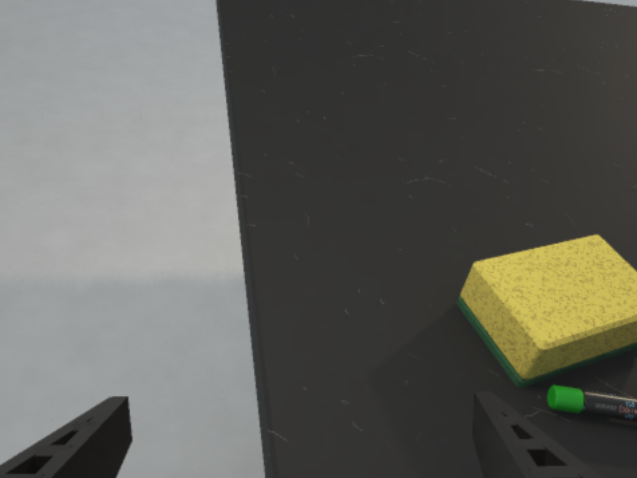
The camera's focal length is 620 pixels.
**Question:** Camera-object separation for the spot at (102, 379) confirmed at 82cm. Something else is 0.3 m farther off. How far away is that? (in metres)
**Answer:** 1.12 m.

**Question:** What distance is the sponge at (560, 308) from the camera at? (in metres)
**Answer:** 0.244 m.

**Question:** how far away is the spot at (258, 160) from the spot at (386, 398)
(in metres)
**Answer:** 0.155 m.

